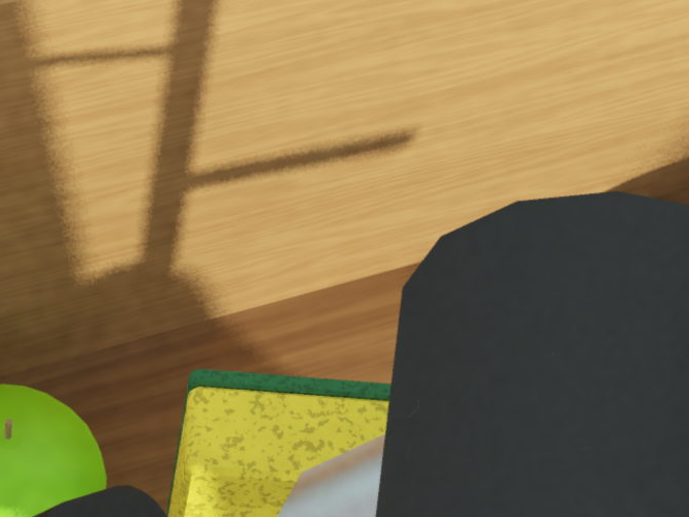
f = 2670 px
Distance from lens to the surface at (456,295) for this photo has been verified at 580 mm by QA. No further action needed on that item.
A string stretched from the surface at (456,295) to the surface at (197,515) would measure 194 mm.
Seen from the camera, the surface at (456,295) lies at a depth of 580 mm.
